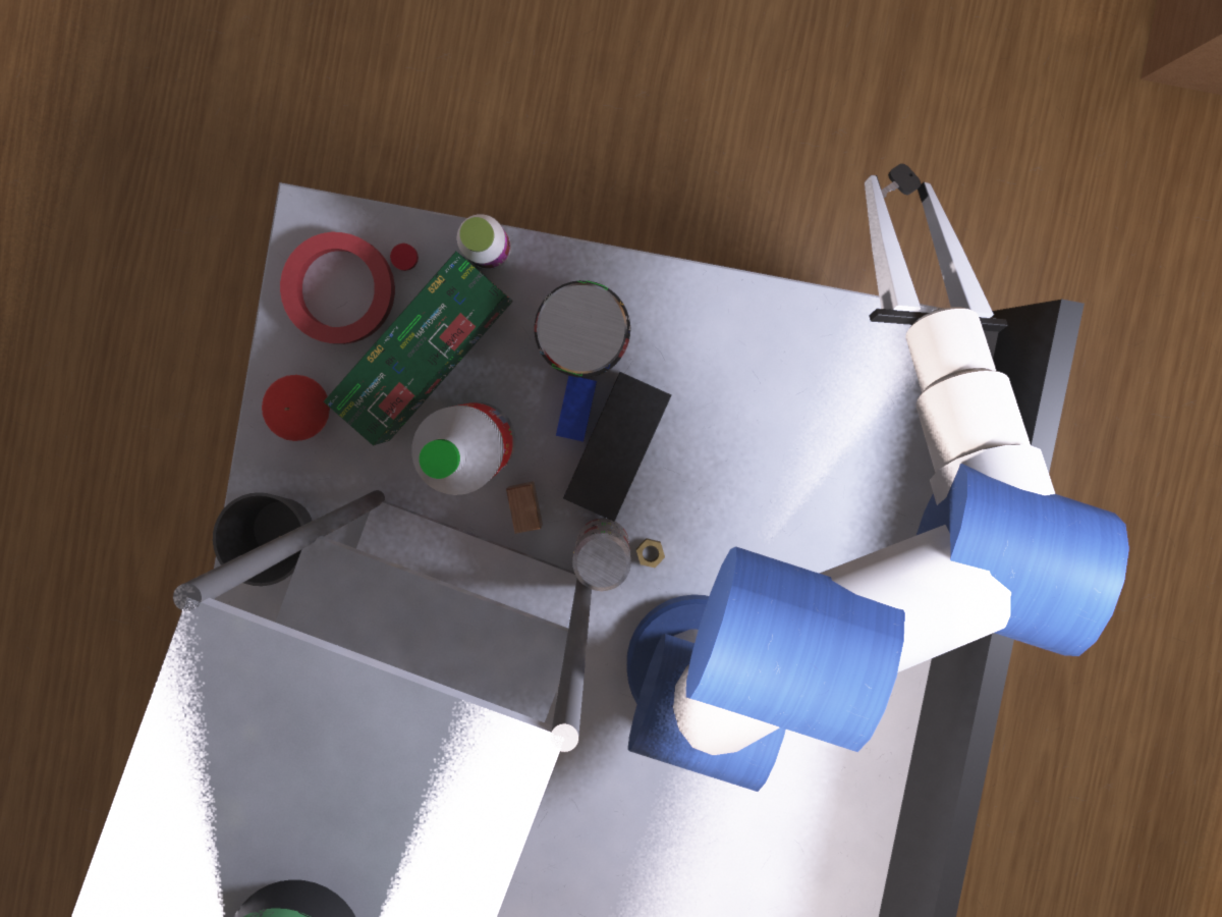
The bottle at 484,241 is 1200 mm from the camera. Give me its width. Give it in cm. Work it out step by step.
Depth = 120.0 cm (from the question)
Opposite edges: (467, 258), (500, 225)
Size in pixels = √((500 - 467)² + (258 - 225)²) = 47 px
Focal length ≈ 1320 px
Real size = depth × size in pixels / focal length = 120.0 × 47 / 1320 = 4.3 cm
